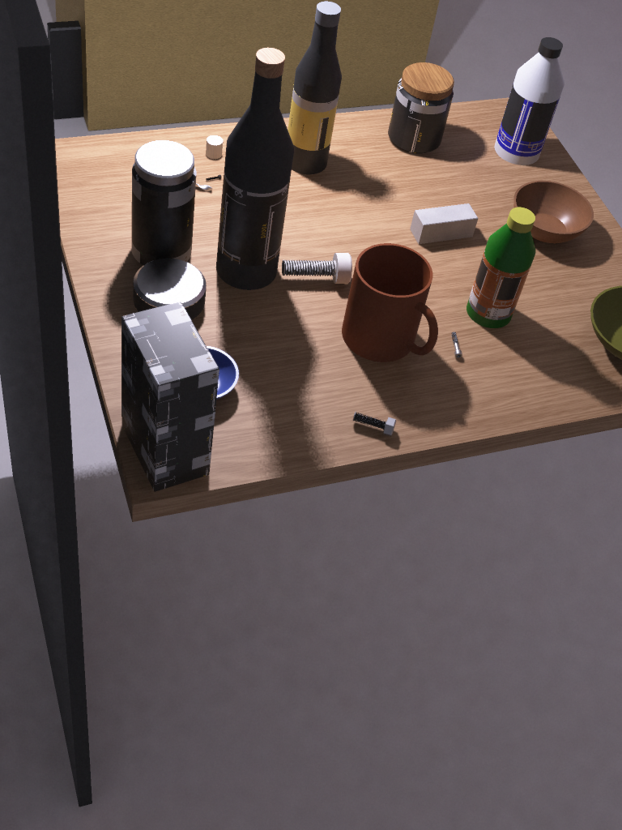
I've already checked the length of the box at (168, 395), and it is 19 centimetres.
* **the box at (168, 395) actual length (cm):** 19
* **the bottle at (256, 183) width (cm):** 7.4
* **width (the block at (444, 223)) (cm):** 4.3
